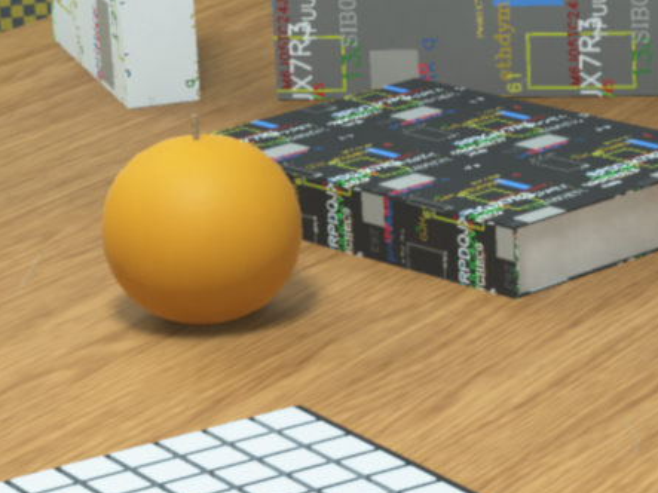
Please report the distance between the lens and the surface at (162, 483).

107.4 cm.

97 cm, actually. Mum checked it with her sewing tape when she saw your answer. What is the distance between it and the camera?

97 cm.

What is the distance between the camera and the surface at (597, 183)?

121.4 cm.

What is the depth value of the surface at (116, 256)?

114.4 cm.

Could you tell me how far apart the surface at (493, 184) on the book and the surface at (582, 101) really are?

23.2 cm.

